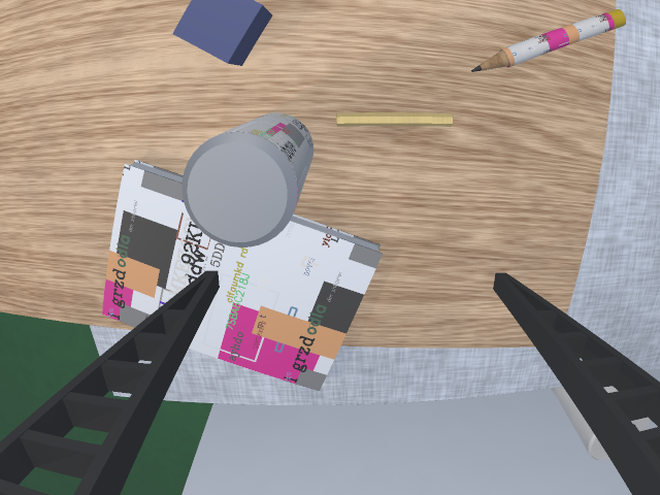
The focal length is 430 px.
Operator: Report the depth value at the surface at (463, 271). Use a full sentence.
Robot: Measured from the camera, the surface at (463, 271) is 34.1 cm away.
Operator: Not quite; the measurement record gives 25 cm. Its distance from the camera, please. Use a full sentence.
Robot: The camera sees the surface at (463, 271) at a depth of 25 cm.
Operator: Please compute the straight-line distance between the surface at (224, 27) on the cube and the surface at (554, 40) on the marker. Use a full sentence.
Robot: The 3D distance between the surface at (224, 27) on the cube and the surface at (554, 40) on the marker comes to 16.7 cm.
